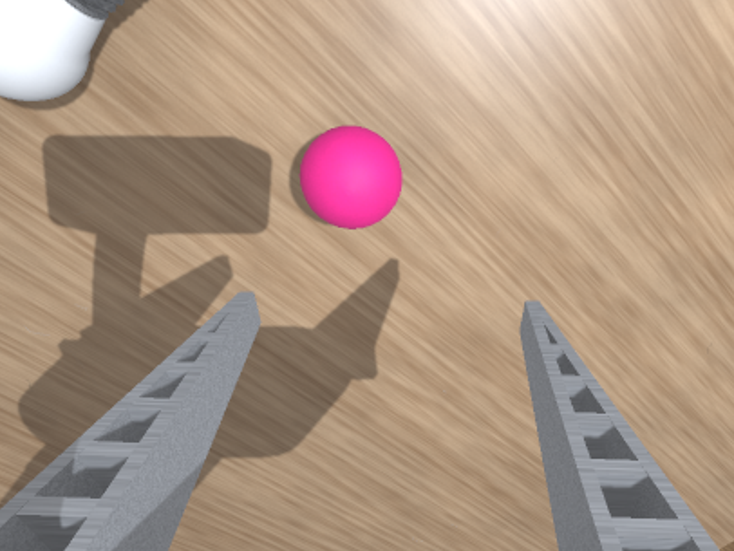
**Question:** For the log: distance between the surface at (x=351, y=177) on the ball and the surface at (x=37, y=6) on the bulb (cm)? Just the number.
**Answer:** 11.1

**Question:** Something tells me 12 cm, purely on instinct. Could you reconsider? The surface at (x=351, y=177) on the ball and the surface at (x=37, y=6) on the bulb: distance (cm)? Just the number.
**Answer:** 11.1

